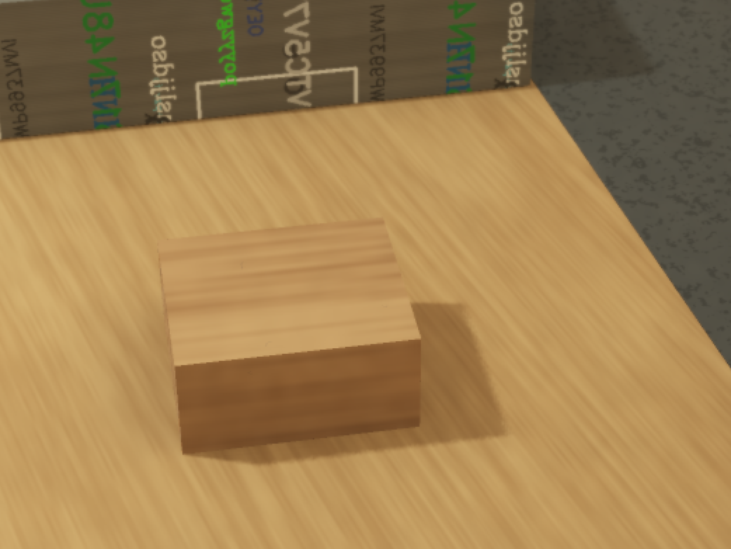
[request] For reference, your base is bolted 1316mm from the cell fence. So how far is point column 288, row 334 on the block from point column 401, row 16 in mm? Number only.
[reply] 123
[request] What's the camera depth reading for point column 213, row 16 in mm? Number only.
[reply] 431
